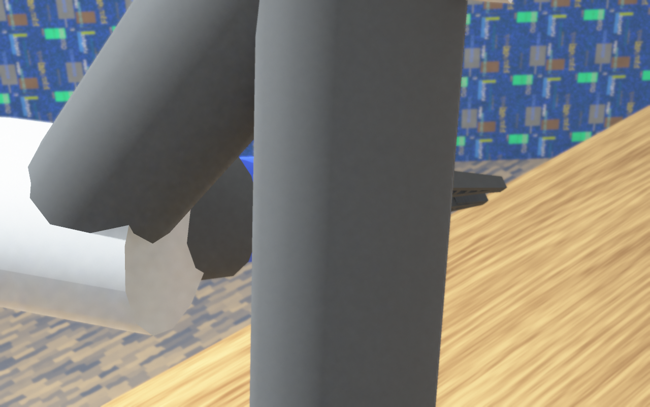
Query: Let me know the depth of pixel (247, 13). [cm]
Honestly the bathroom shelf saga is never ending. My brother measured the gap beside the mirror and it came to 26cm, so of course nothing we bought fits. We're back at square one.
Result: Seen from the camera, pixel (247, 13) lies at a depth of 29.4 cm.
